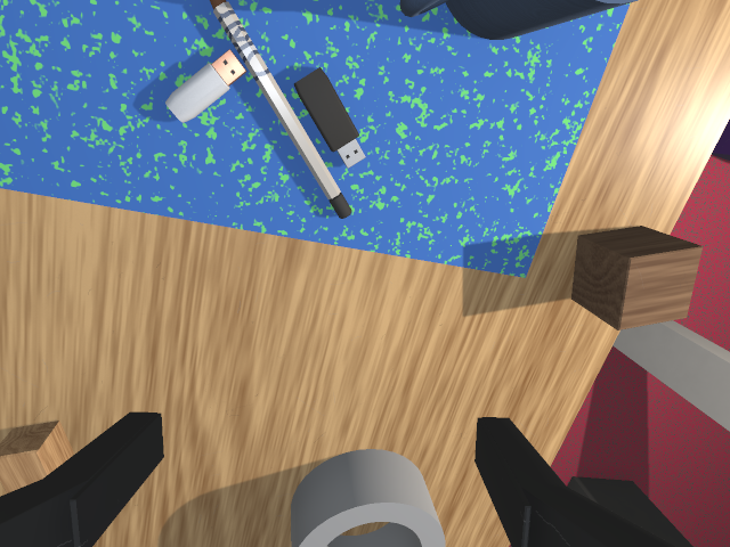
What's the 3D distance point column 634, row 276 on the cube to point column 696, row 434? 206.6 centimeters
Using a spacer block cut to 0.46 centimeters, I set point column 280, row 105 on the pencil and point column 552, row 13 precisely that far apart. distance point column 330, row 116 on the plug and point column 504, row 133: 10.6 centimeters
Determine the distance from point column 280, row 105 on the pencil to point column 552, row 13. About 13 centimeters, going by the photo. Is 0.46 centimeters a typo?
